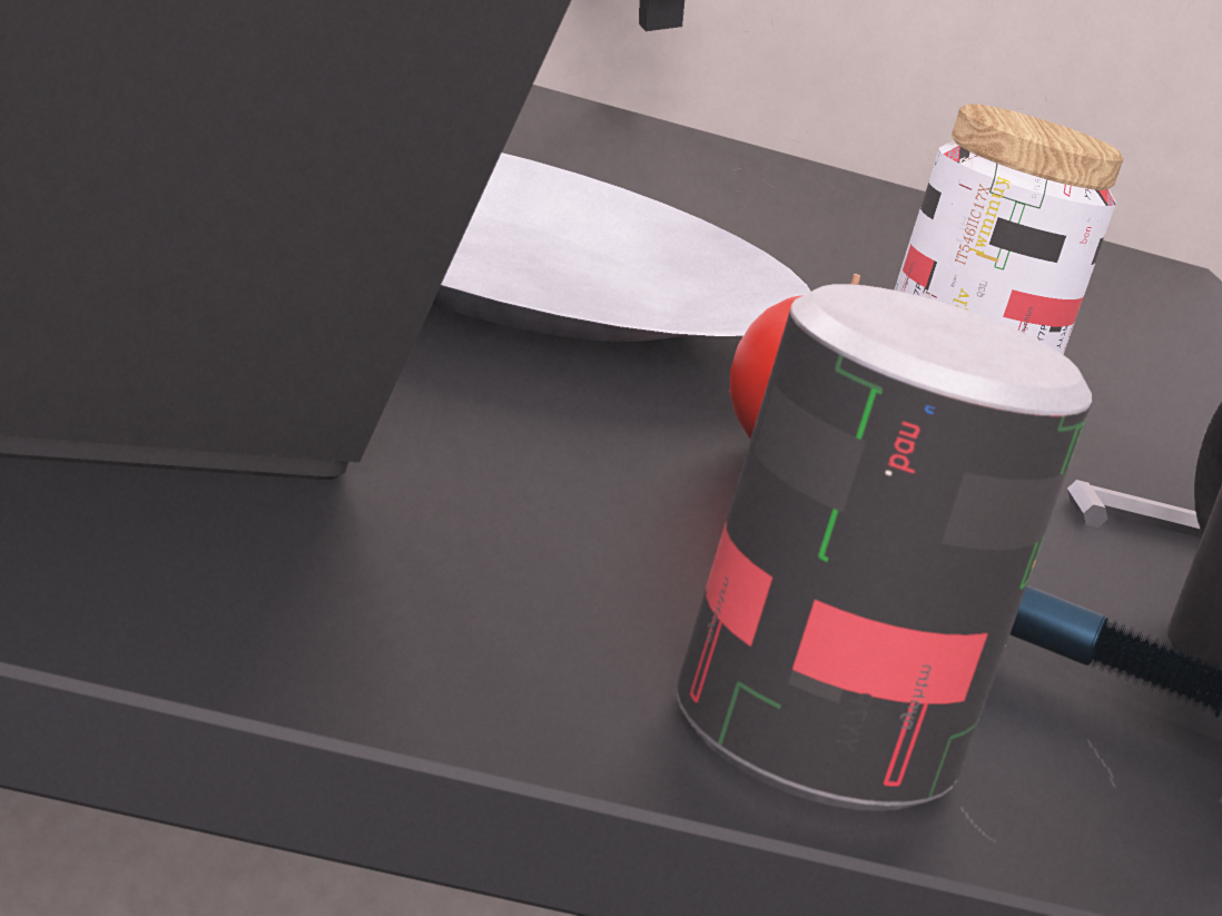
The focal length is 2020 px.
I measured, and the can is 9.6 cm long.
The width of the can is 5.5 cm.
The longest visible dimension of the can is 9.6 cm.
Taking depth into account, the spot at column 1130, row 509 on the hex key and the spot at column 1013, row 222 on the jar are 9.7 cm apart.
